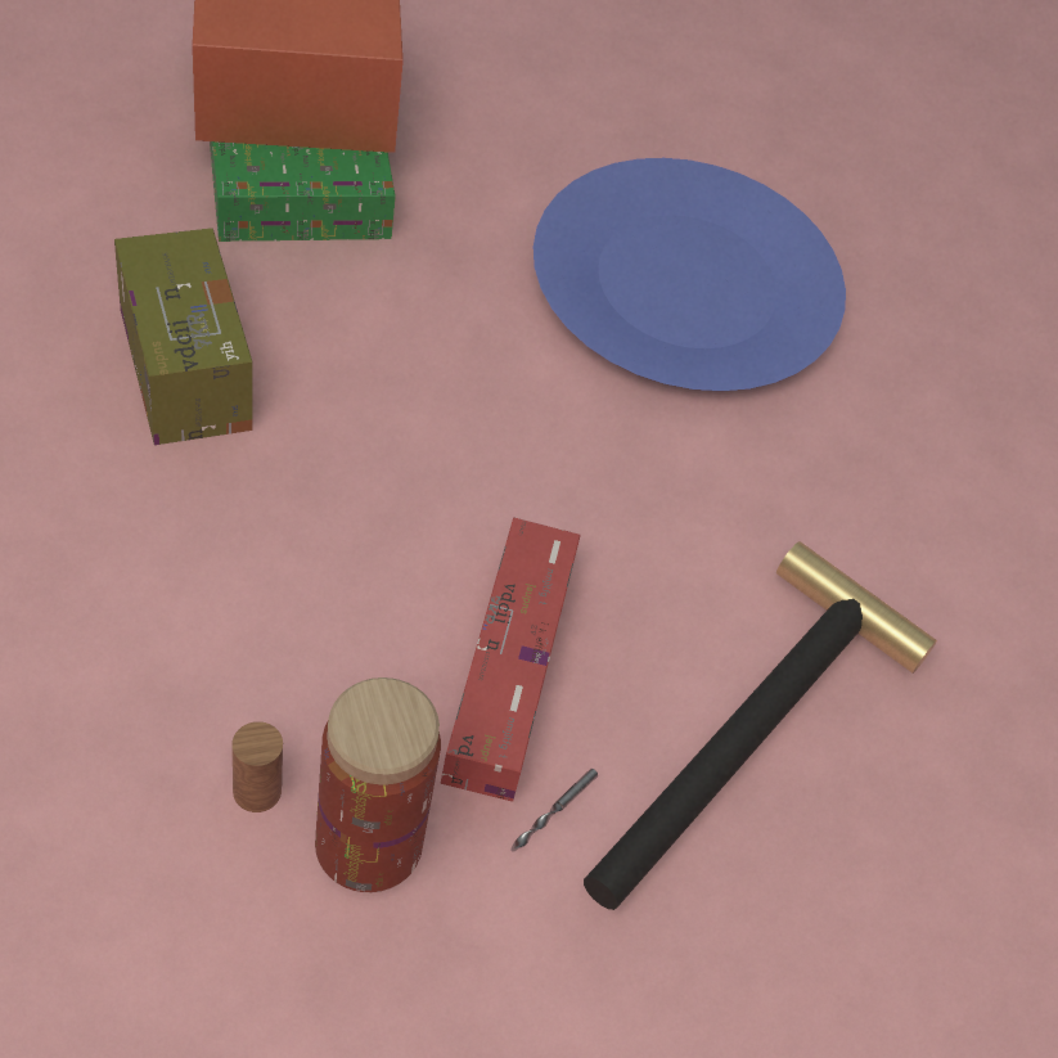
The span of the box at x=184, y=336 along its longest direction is 5.4 in.
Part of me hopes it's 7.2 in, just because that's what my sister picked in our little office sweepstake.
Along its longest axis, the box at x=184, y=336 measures 5.4 in.
